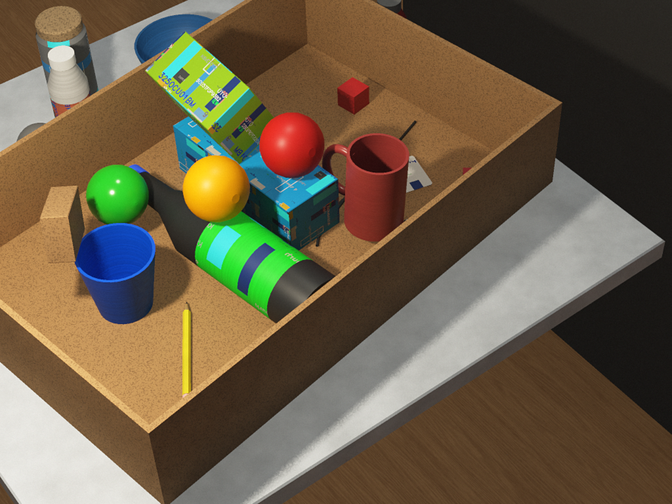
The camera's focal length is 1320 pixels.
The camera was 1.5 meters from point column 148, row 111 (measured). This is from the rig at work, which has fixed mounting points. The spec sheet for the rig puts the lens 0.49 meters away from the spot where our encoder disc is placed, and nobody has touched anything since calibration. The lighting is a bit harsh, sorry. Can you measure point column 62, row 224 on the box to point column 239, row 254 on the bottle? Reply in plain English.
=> It comes to 0.18 meters.
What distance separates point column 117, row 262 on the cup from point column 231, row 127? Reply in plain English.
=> 0.18 meters
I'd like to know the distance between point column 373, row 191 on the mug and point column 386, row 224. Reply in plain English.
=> Straight line: 0.05 meters.
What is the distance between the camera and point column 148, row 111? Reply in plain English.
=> 1.5 meters from the camera.
